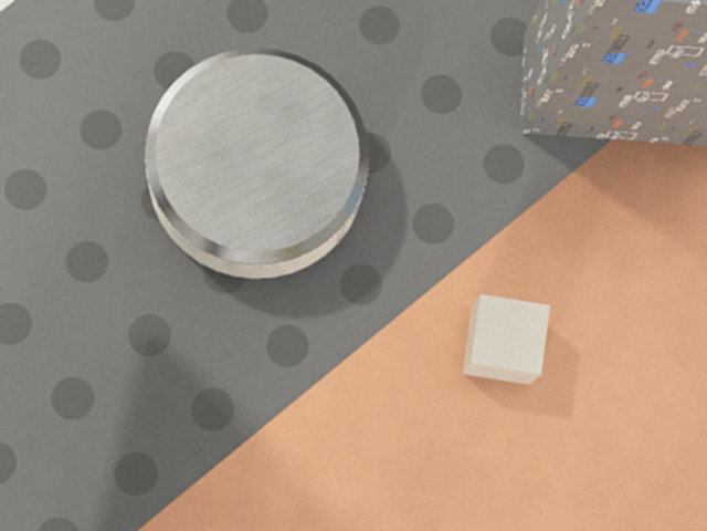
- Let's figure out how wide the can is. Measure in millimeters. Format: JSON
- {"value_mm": 84}
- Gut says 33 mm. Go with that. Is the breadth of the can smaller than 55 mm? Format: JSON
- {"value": false}
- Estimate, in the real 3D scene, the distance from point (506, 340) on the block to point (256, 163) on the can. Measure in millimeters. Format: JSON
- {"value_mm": 115}
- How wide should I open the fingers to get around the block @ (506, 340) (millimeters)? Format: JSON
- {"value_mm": 29}
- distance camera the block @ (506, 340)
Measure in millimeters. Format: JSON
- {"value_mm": 670}
